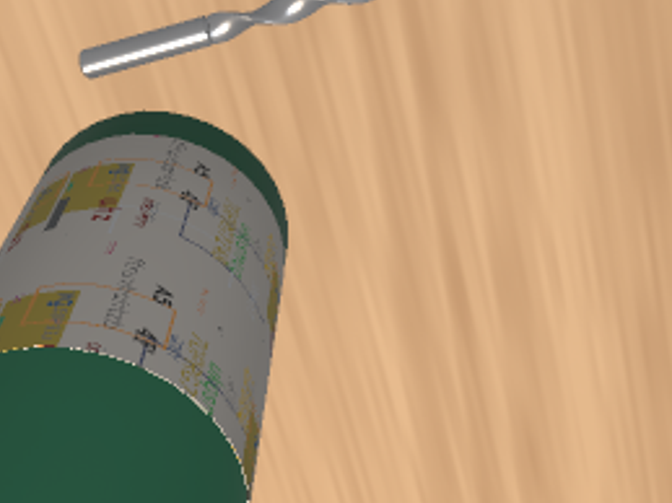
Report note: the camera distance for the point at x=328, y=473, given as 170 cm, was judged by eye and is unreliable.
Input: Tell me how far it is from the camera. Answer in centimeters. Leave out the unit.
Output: 35.8
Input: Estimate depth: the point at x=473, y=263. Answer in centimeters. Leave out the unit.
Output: 32.5
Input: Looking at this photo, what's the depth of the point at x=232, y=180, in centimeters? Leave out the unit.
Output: 29.2
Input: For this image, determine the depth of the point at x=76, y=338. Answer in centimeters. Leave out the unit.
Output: 21.5
